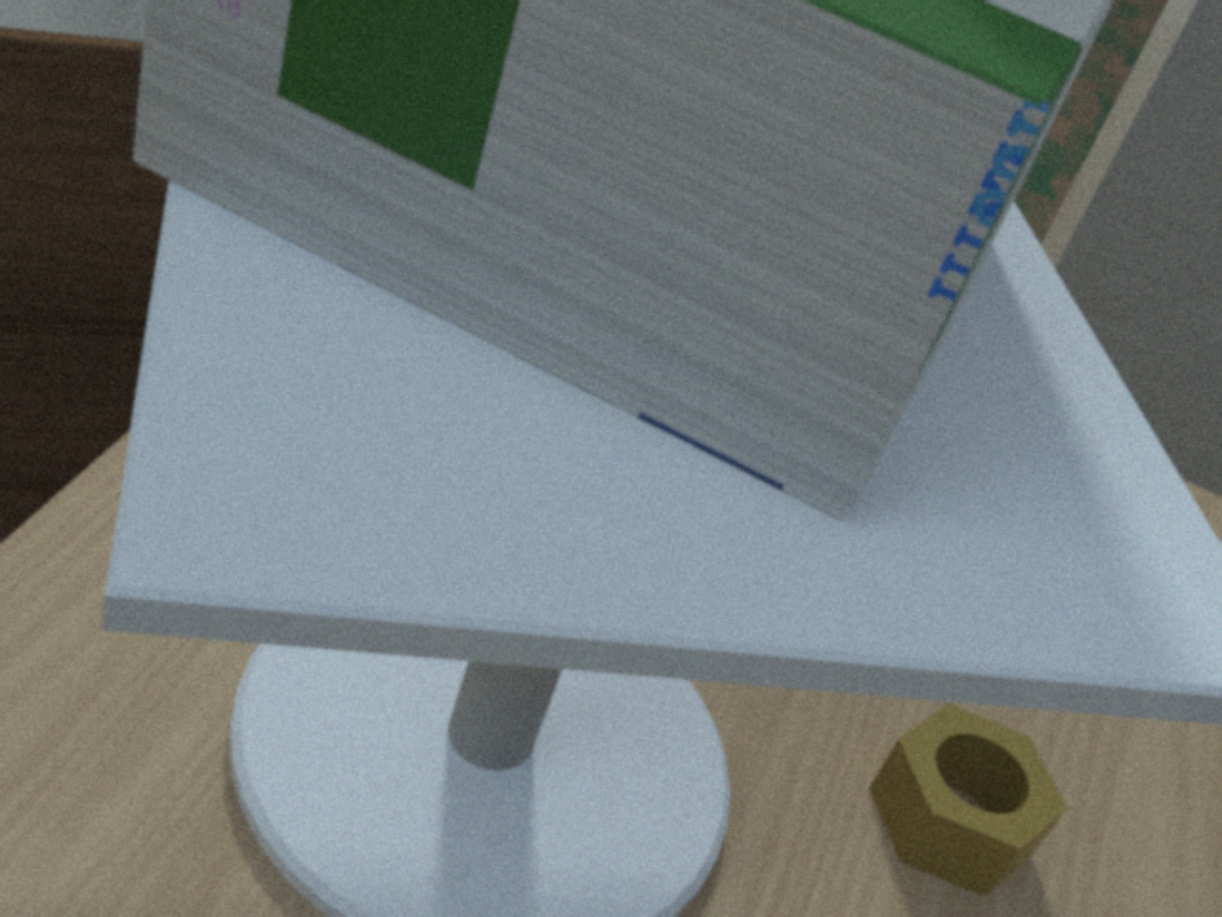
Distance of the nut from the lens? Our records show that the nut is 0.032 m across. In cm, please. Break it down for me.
True span = 3.2 cm (from the question)
Edge pixels: (894, 748), (1033, 849)
Apparent span = √((1033 − 894)² + (849 − 748)²) = 172 px
Focal length ≈ 1560 px
Distance from the camera = focal length × true span ÷ apparent span = 1560 × 3.2 ÷ 172 = 29.0 cm
